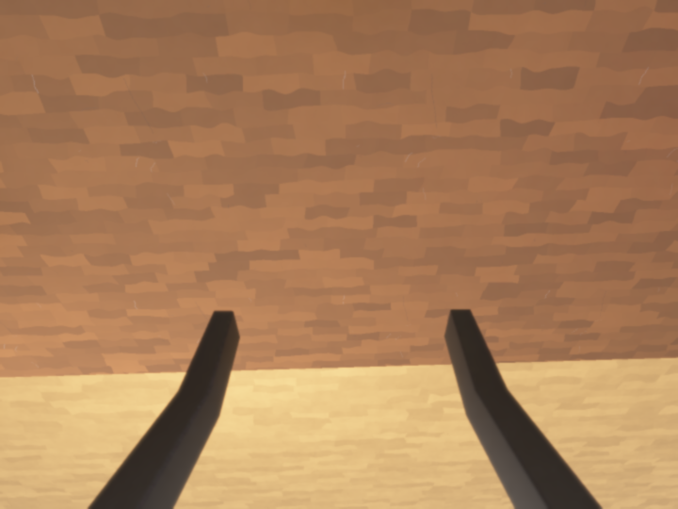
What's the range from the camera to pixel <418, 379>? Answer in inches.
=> 64.7 inches
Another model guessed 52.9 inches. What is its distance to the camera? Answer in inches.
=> 64.7 inches
